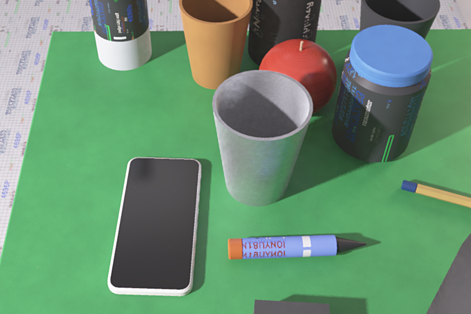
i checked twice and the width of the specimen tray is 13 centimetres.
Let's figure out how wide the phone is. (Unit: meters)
0.07 m.

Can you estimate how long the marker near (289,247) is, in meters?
0.12 m.

